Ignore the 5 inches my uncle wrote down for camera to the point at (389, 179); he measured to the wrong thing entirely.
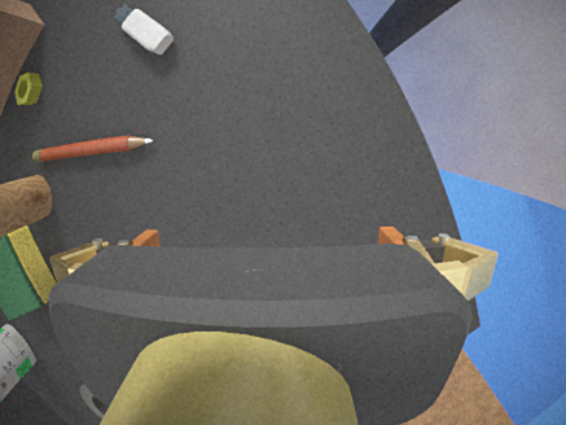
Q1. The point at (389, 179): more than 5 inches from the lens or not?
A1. Yes.

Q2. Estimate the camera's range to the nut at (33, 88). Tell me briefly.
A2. Roughly 5 inches from the viewpoint.

